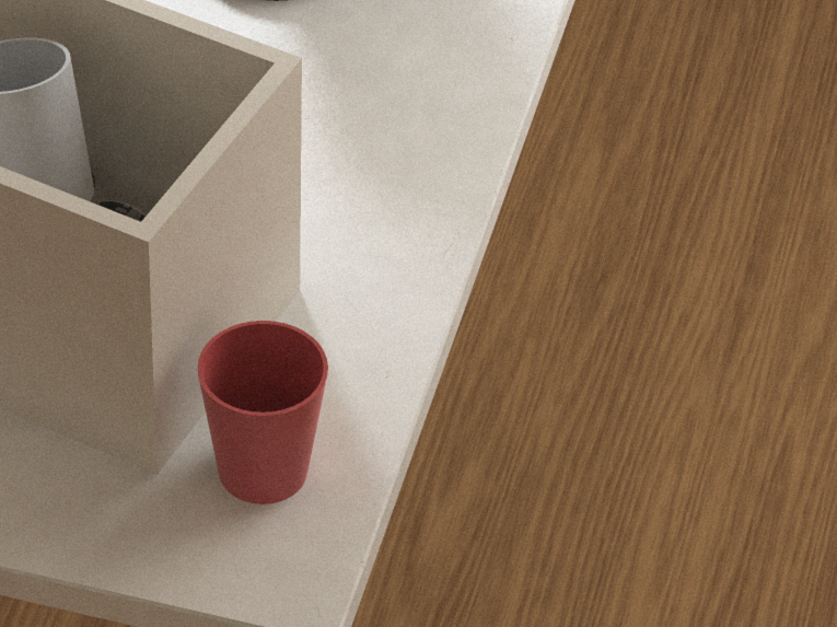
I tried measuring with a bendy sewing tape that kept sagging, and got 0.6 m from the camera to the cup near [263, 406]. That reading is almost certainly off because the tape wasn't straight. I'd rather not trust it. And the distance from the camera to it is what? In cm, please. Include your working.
True size ≈ 7.7 cm
Endpoints: (208, 422), (322, 400)
Apparent size = √((322 − 208)² + (422 − 400)²) = 116 px
Focal length ≈ 3390 px
Depth = focal length × true size ÷ apparent size = 3390 × 7.7 ÷ 116 = 225.0 cm
